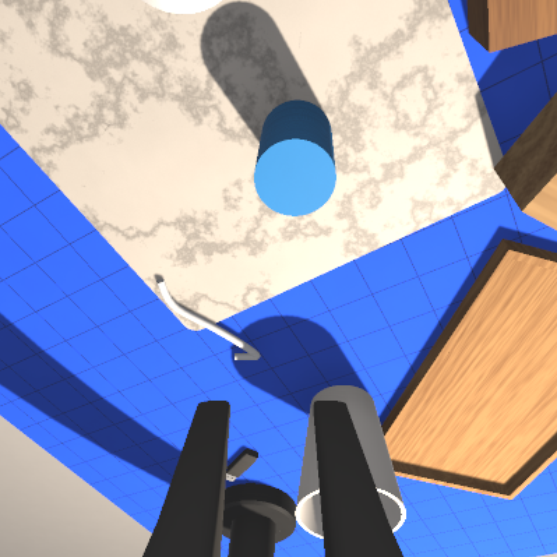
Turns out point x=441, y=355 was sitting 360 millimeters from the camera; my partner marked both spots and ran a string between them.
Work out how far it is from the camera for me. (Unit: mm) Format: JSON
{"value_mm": 360}
